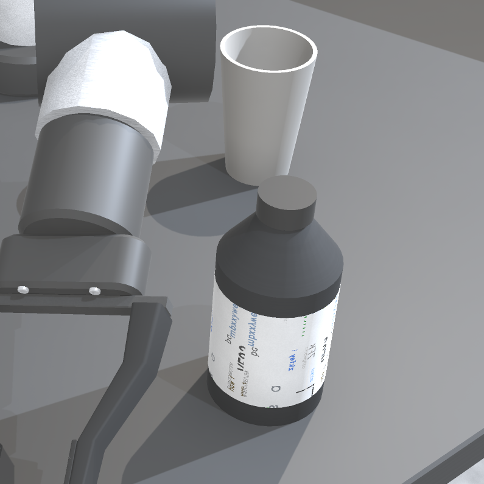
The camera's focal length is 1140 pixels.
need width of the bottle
For the bottle, the width is 6.5 cm.
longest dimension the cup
The overall length of the cup works out to 11.1 cm.
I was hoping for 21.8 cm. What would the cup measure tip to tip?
The span of the cup along its longest direction is 11.1 cm.
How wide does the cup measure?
The physical width of the cup comes out to 5.7 cm.
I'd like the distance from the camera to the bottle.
The range from the camera to the bottle is 58.3 cm.
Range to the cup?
Relative to the camera, the cup sits at a depth of 76.5 cm.
